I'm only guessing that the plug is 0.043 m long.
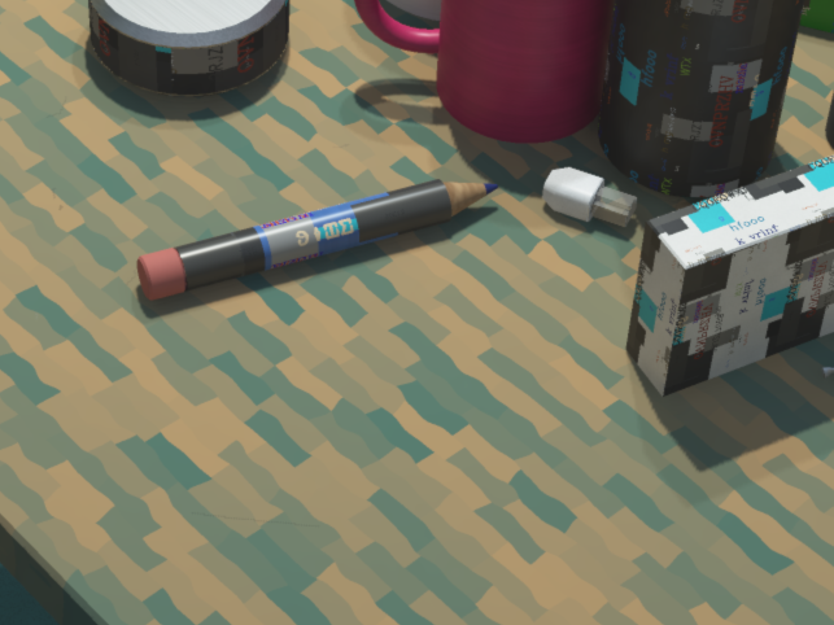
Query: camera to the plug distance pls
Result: 0.981 m.
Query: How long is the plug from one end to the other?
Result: 0.037 m.
